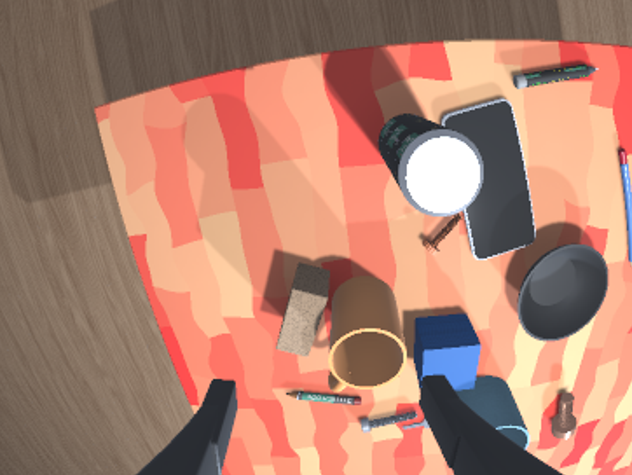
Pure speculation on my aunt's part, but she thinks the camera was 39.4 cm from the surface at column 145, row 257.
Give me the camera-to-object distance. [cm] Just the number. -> 40.5
